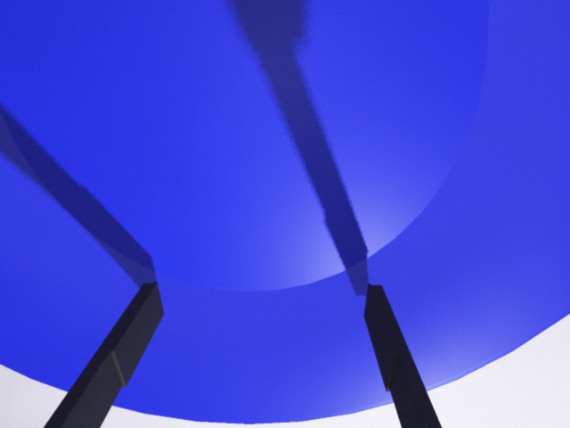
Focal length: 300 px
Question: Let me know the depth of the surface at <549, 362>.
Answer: 5.7 inches, roughly.

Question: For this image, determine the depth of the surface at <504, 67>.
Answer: Depth: 3.2 inches.

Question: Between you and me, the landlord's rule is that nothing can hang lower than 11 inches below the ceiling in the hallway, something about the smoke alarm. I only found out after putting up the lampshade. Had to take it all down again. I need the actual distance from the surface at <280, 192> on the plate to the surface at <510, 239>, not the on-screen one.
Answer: Around 3 inches, point to point.

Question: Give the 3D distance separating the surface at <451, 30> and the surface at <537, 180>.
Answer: About 2 inches.

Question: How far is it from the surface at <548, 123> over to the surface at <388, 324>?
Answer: ~2.8 inches

